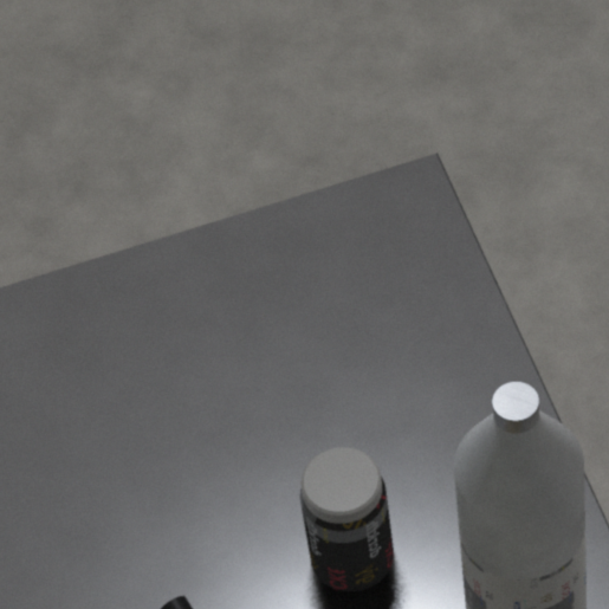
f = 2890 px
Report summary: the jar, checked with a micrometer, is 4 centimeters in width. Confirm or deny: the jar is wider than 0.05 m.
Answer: No.
